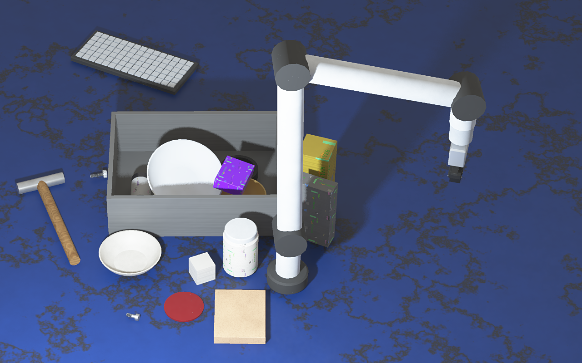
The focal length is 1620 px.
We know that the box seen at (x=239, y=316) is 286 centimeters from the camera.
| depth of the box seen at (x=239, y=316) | 286 centimeters. |
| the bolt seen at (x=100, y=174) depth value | 313 centimeters. |
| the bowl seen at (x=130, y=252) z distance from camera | 299 centimeters. |
